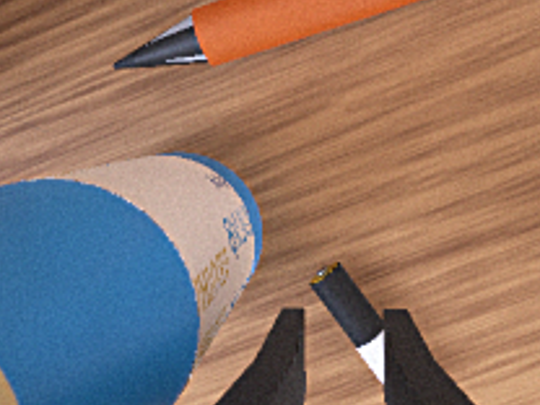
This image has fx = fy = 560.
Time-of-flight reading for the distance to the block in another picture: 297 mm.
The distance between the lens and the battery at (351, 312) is 154 mm.
